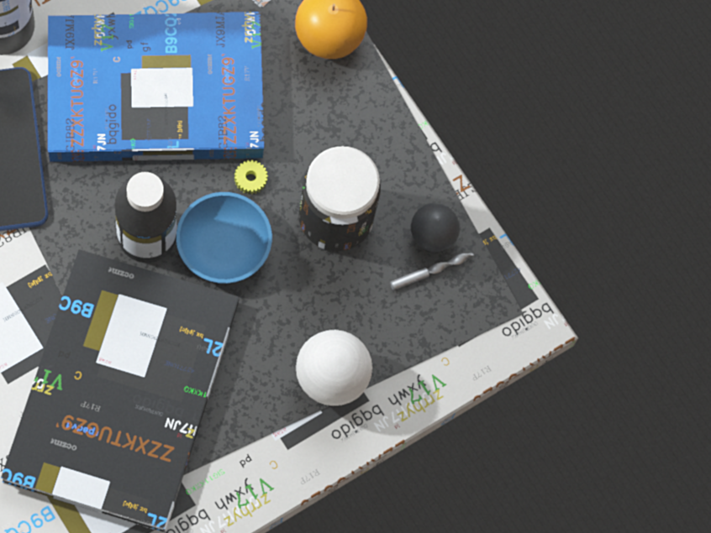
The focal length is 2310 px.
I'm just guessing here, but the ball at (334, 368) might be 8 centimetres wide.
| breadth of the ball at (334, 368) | 6 centimetres |
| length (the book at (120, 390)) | 21 centimetres |
